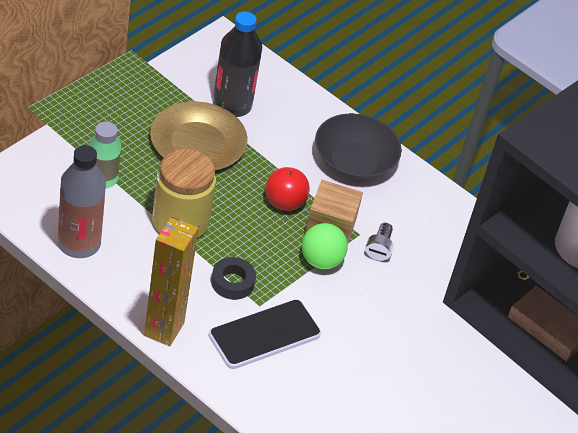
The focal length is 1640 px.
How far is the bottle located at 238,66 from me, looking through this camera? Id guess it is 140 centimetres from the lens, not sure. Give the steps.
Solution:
Real size: about 5.9 cm
Opposite edges: (218, 60), (259, 66)
Apparent size = sqrt((259 - 218)^2 + (66 - 60)^2) = 41 px
Distance = focal length * real size / apparent size = 1640 * 5.9 / 41 = 236.0 cm
